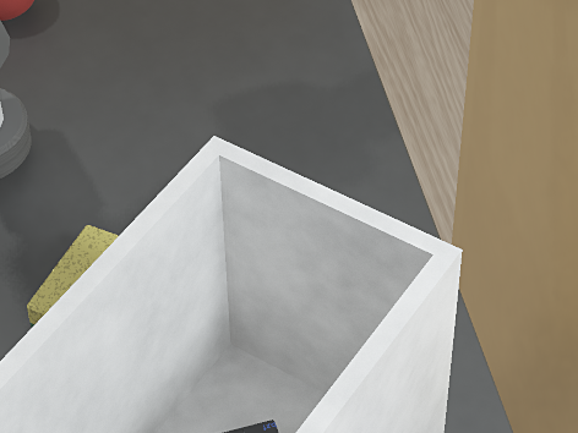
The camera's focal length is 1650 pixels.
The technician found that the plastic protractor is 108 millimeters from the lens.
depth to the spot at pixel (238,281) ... 1254 millimeters
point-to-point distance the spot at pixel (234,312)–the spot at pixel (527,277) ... 603 millimeters
